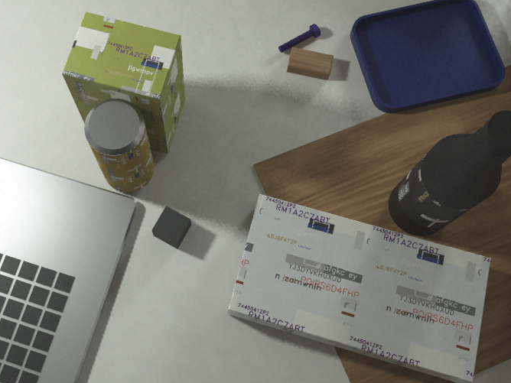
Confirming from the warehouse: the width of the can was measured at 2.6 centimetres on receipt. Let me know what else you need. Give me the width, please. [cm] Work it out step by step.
Real size: about 2.6 cm (as stated)
There's nothing to calculate: the width is 2.6 cm.
